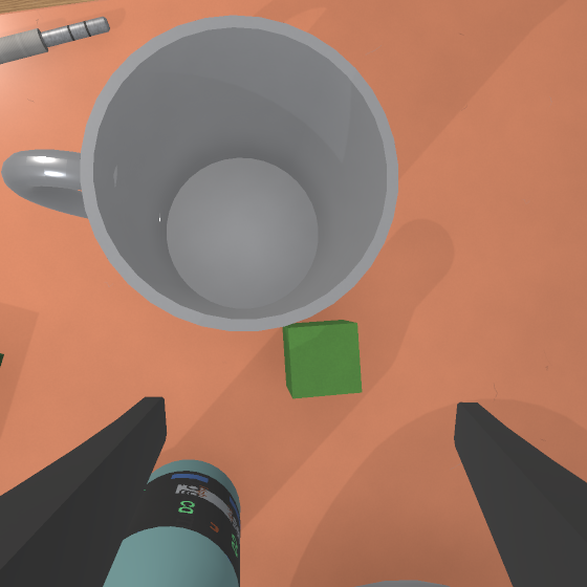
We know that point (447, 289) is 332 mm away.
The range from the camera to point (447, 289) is 332 mm.
